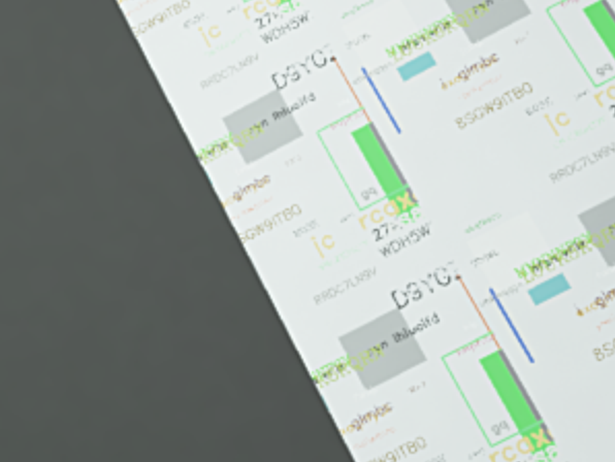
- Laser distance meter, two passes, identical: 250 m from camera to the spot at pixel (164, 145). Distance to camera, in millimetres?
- Roughly 249 mm. The 250 m figure must have the wrong number or unit.
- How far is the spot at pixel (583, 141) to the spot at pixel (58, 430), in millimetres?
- Around 152 mm.
